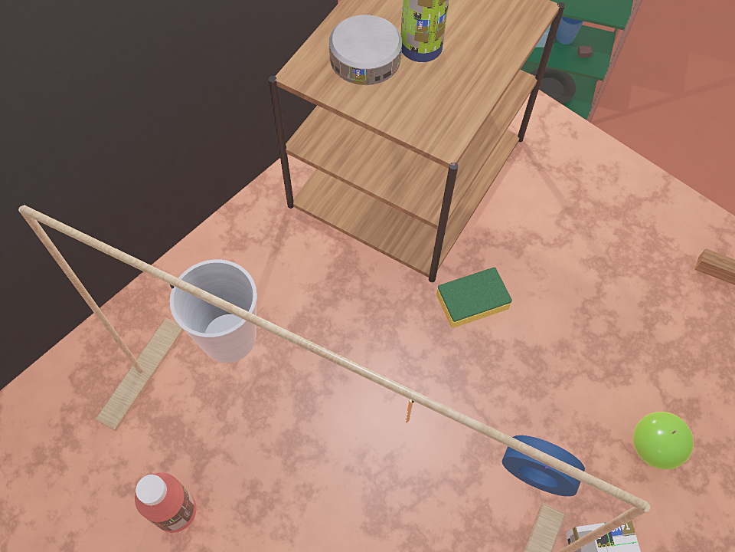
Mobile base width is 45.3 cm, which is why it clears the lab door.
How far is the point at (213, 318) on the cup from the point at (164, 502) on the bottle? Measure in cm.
approximately 25.1 cm
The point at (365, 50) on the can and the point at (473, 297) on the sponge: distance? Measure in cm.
approximately 36.2 cm
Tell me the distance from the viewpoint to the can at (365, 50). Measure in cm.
approximately 85.1 cm
